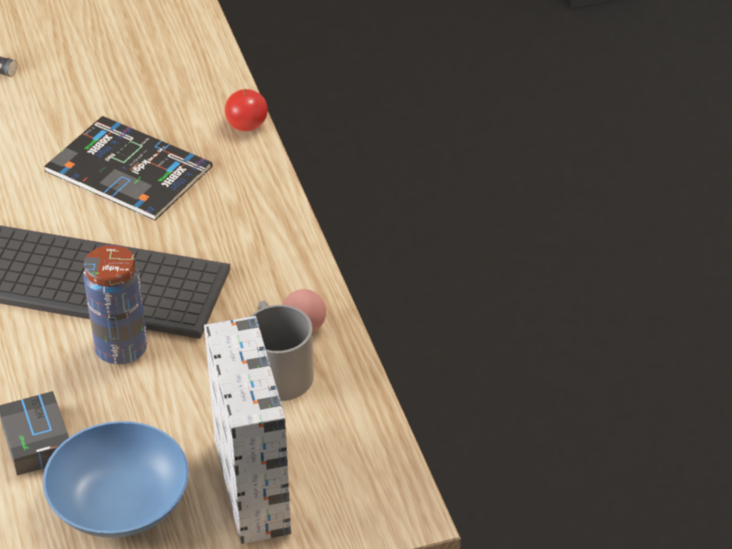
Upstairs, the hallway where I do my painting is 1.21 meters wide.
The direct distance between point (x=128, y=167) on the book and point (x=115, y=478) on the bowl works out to 0.55 meters.
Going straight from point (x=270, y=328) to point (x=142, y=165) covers 0.4 meters.
